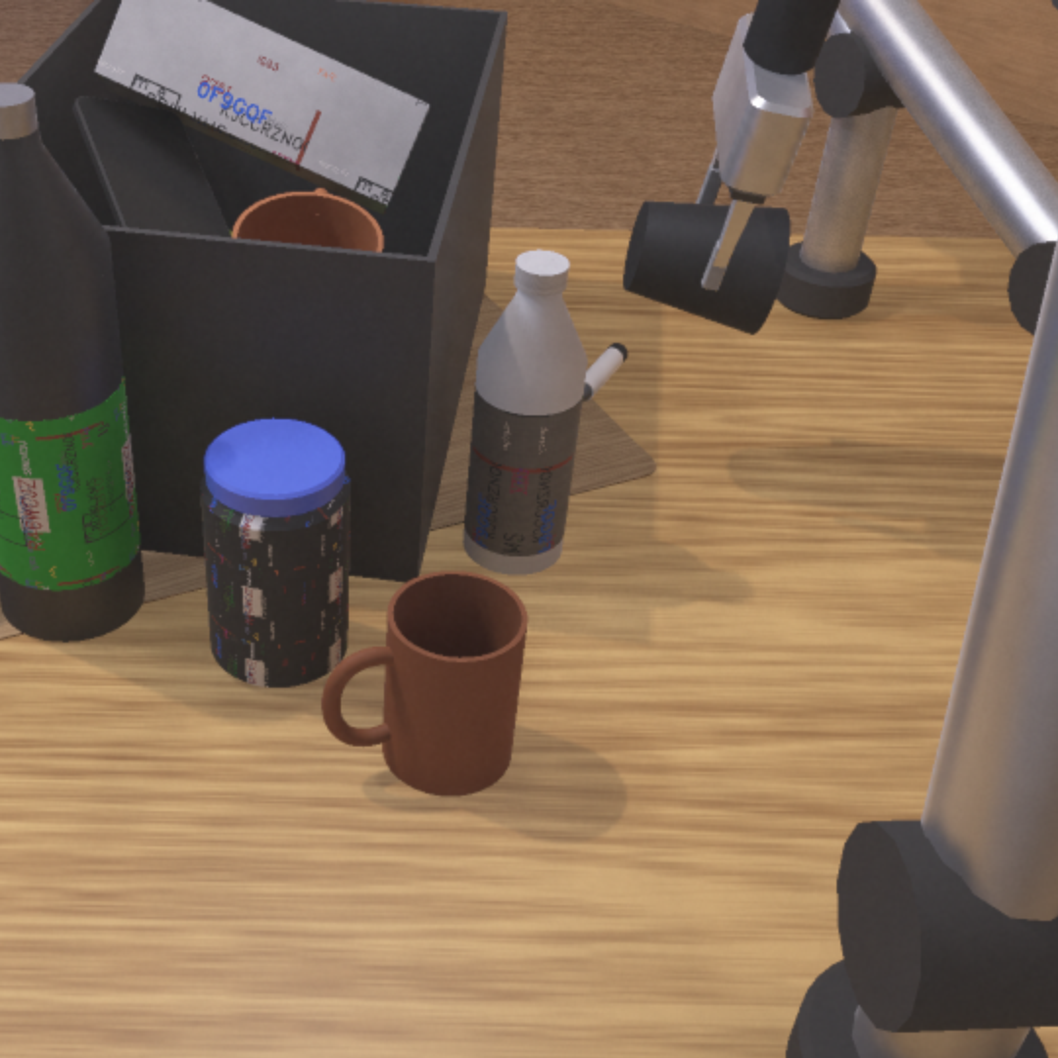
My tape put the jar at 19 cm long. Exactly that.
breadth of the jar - 9.8 cm
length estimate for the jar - 19 cm
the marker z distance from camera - 138.4 cm
